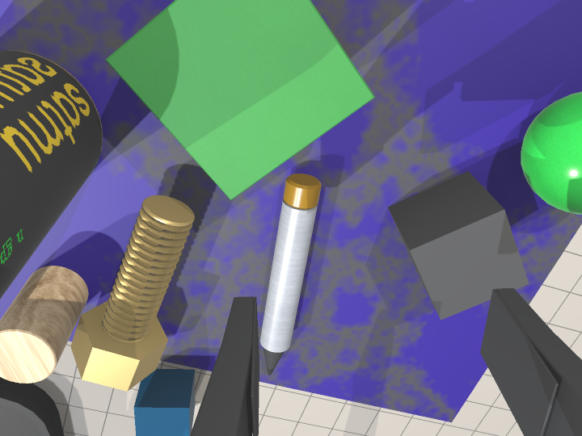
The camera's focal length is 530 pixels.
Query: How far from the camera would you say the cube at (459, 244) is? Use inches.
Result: 7.3 inches, roughly.
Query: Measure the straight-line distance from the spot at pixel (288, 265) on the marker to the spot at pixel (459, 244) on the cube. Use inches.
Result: They're about 2.6 inches apart.
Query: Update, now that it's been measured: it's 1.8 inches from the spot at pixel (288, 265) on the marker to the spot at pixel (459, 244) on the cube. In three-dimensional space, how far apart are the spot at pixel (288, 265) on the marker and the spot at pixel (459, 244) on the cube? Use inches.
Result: I'll go with the given 1.8 inches.
